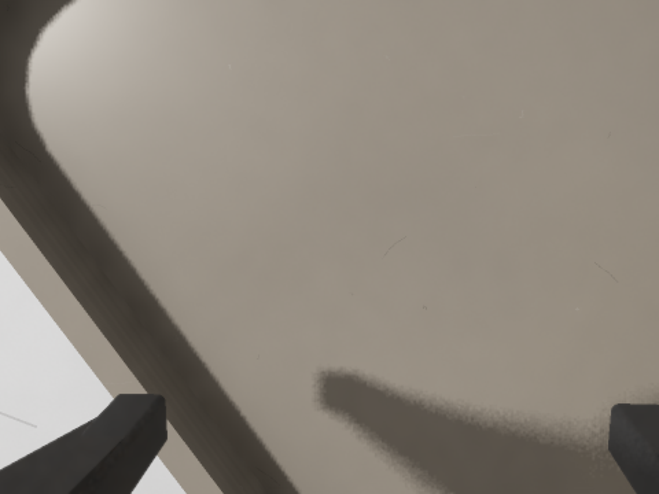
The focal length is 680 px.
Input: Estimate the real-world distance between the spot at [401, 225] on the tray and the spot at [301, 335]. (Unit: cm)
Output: 3.7
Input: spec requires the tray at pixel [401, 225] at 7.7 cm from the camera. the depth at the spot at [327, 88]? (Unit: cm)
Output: 15.7
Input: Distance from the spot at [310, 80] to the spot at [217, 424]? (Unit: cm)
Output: 8.9
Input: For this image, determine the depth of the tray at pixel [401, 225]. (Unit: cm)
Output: 16.2
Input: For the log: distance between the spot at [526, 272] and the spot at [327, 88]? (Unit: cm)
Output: 6.4
